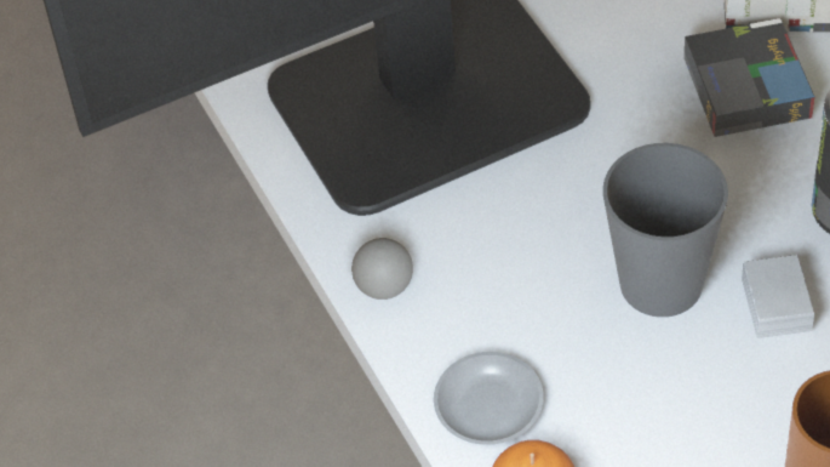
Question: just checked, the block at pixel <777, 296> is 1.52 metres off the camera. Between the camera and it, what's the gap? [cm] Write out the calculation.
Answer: Distance from the camera = 152.0 cm (your figure)
Answer: 152.0 cm
